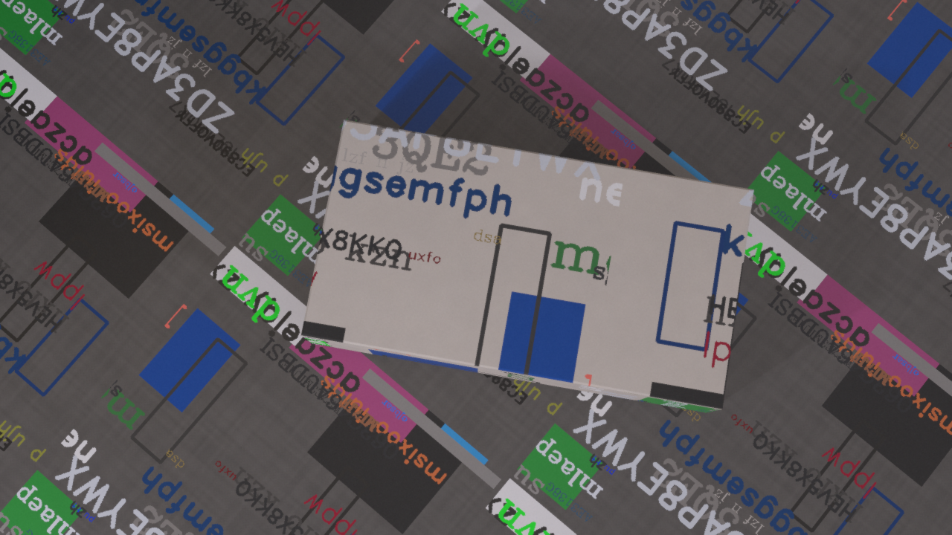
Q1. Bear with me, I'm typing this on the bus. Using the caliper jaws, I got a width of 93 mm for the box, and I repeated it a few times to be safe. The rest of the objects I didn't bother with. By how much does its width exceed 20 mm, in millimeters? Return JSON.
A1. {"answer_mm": 73}

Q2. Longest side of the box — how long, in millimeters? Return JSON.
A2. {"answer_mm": 171}

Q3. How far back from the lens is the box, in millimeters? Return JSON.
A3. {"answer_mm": 498}

